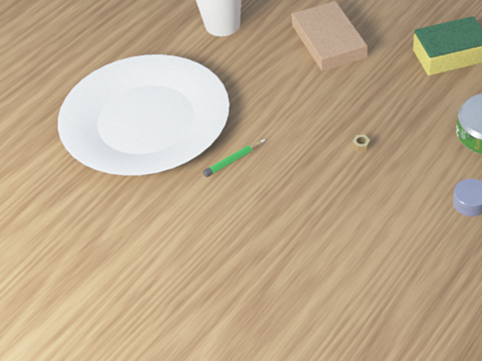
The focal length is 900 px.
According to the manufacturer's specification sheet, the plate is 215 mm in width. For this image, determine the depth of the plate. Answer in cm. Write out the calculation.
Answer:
Physical size ≈ 21.5 cm (as stated)
Edges: (58, 127), (228, 101)
Size in the image = √((228 − 58)² + (127 − 101)²) = 172 px
Depth = focal length × physical size ÷ size in the image = 900 × 21.5 ÷ 172 = 112.5 cm
